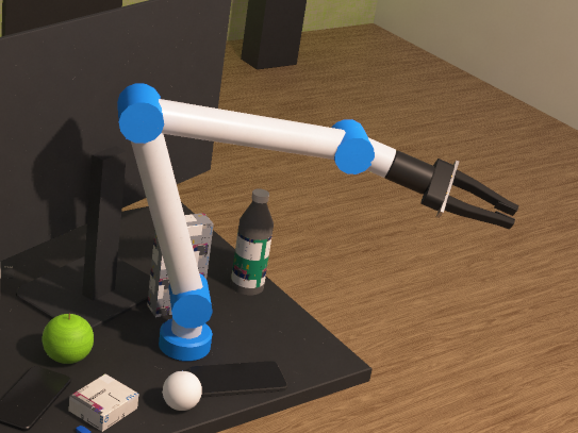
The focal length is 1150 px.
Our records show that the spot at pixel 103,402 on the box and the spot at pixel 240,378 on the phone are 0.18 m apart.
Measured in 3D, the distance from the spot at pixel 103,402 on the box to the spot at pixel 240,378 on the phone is 0.18 m.
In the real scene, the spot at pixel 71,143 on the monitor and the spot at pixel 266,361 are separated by 0.36 m, point to point.
